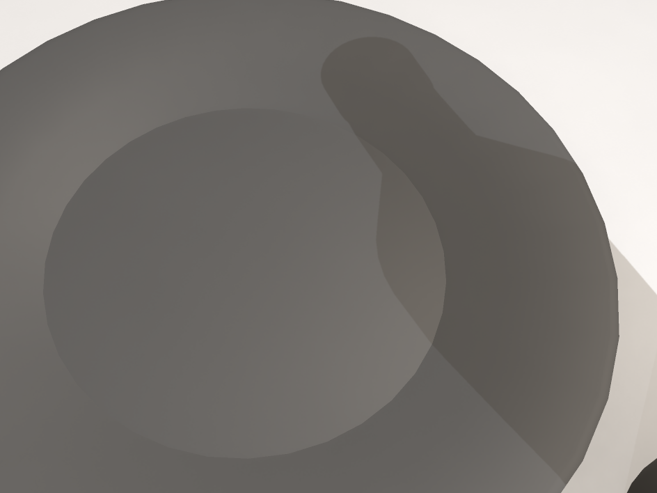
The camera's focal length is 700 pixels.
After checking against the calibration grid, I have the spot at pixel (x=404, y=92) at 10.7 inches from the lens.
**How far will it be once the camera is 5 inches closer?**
5.7 inches

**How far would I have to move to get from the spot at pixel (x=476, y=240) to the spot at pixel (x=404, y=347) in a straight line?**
1.9 inches

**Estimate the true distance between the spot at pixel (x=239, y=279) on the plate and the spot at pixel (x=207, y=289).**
0.4 inches

